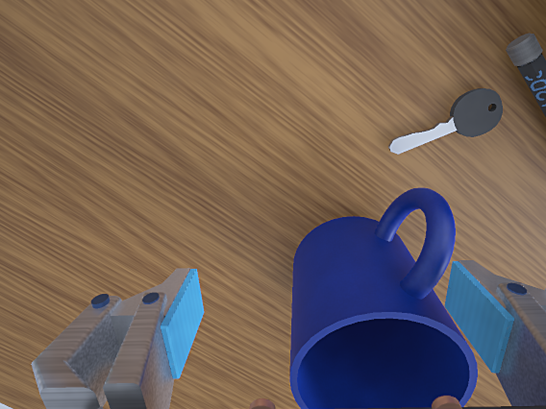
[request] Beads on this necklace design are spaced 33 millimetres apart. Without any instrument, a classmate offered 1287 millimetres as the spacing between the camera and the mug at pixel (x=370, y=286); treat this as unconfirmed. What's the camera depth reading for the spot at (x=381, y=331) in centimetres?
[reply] 17.7
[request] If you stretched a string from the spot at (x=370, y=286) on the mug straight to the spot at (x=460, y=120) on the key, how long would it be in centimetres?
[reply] 9.8
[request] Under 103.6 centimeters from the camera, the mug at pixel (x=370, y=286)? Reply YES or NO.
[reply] YES
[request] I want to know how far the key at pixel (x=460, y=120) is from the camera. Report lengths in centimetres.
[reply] 14.1
